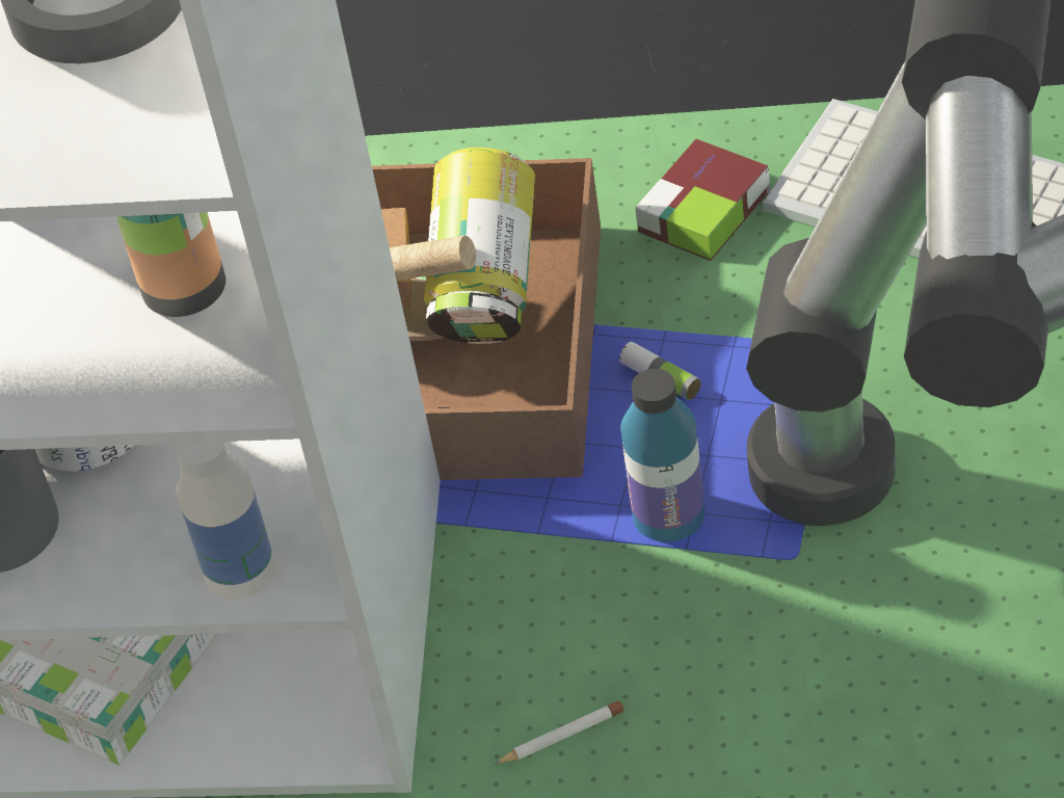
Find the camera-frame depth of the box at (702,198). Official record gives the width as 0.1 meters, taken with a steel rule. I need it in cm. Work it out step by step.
True span = 10.0 cm (your figure)
Opposite edges: (665, 243), (739, 155)
Span in the image = √((739 − 665)² + (243 − 155)²) = 115 px
Focal length ≈ 2670 px
Depth = focal length × true span / span in the image = 2670 × 10.0 / 115 = 232.2 cm
